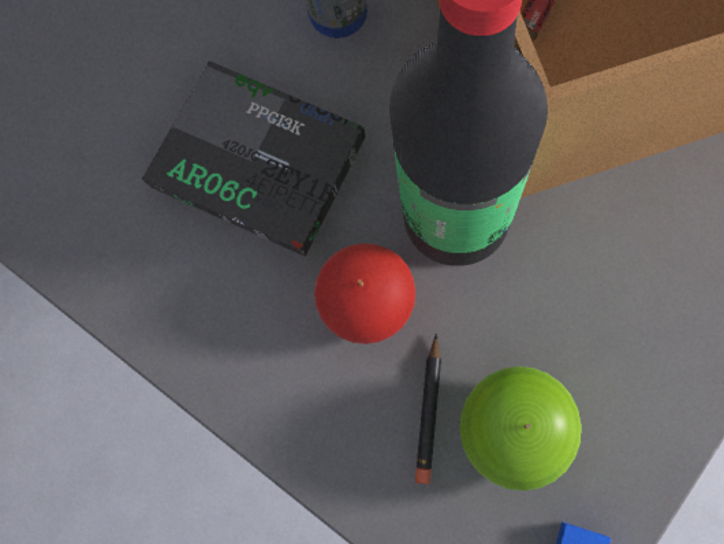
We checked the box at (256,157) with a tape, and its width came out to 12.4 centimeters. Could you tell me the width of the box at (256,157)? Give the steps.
True size ≈ 12.4 cm (given)
No estimate is needed, so the answer is 12.4 cm.
